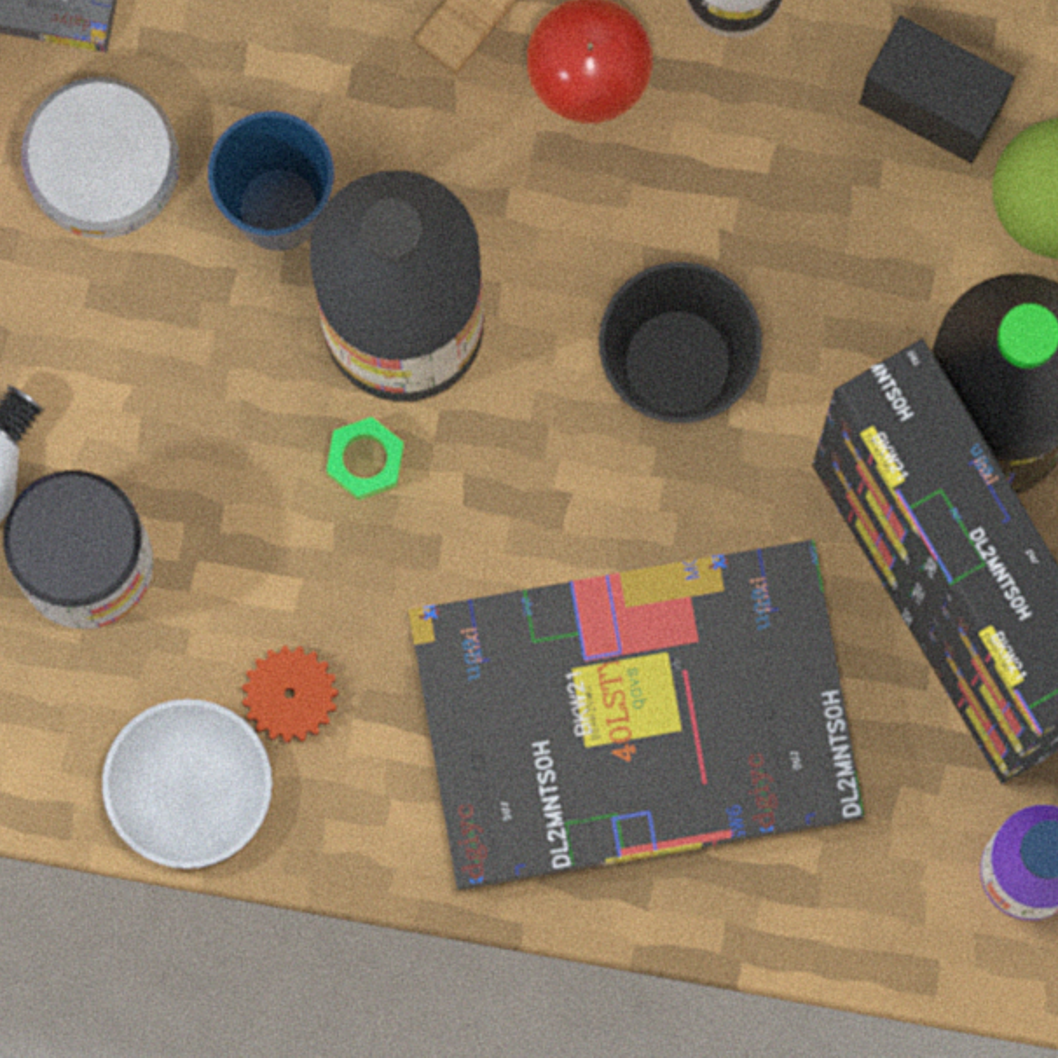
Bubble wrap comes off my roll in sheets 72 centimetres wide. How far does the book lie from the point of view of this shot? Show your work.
Actual size ~ 22.2 cm
Endpoints: (434, 749), (838, 678)
Size in pixels = sqrt((838 - 434)**2 + (749 - 678)**2) = 410 px
Focal length ~ 6840 px
Depth = focal length * actual size / size in pixels = 6840 * 22.2 / 410 = 370.4 cm
